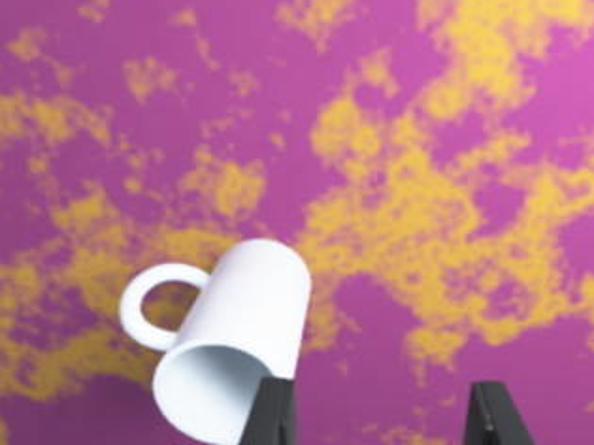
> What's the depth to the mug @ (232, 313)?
about 26.2 centimeters
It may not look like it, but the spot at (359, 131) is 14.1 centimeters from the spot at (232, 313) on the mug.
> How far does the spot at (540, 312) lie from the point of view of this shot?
about 36.4 centimeters
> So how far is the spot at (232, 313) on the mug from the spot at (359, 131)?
14.1 centimeters
